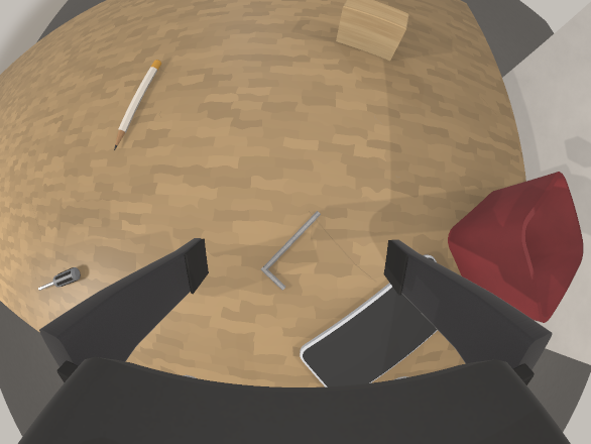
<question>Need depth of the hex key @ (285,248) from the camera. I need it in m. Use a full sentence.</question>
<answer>Along the camera's viewing axis, the hex key @ (285,248) is 0.187 m out.</answer>
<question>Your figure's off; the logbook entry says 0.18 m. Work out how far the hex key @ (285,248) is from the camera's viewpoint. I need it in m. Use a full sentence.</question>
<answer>The hex key @ (285,248) sits 0.18 m from the camera.</answer>
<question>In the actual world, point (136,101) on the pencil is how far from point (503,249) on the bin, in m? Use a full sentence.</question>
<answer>Point (136,101) on the pencil and point (503,249) on the bin are 0.341 m apart.</answer>
